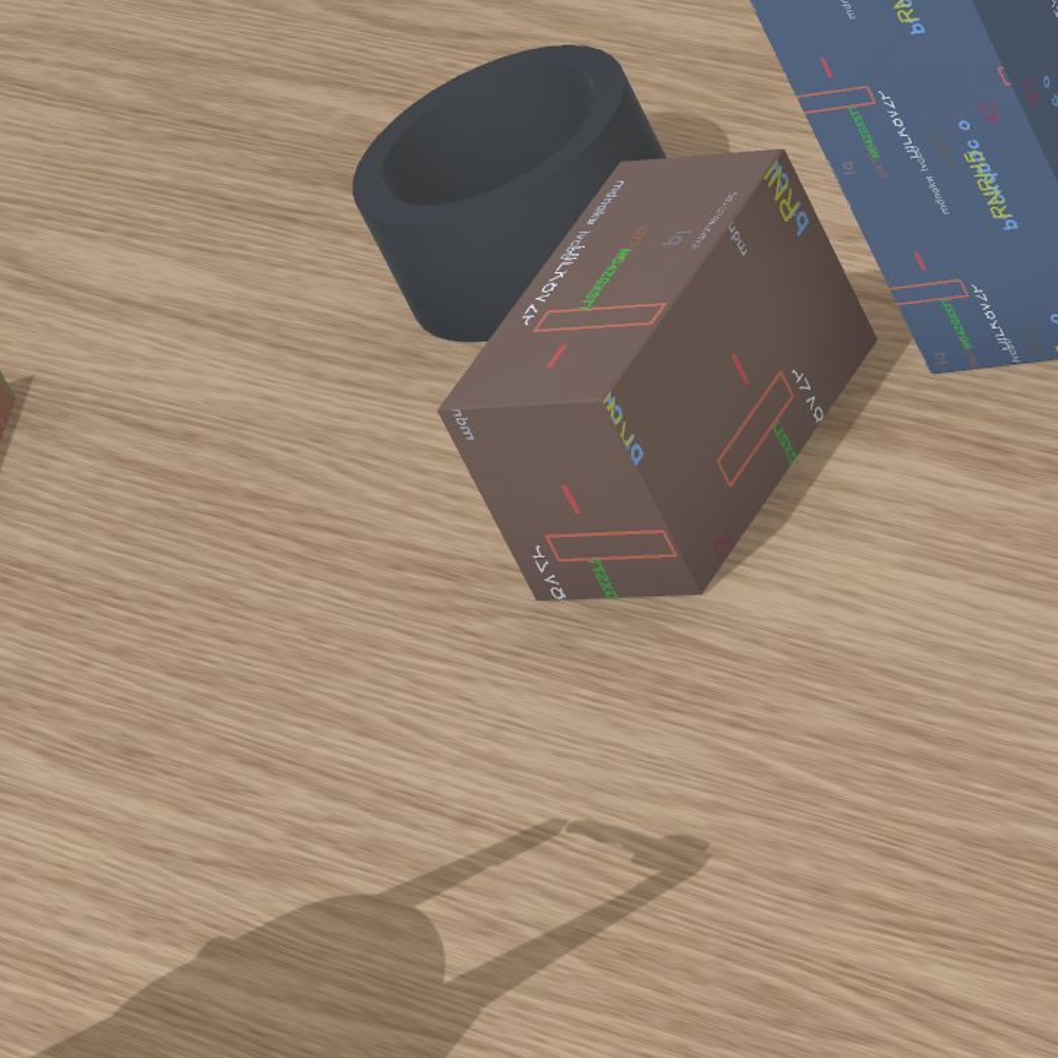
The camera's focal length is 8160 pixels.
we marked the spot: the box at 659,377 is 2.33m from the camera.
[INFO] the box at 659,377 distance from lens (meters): 2.33
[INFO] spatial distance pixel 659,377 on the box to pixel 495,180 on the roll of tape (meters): 0.26
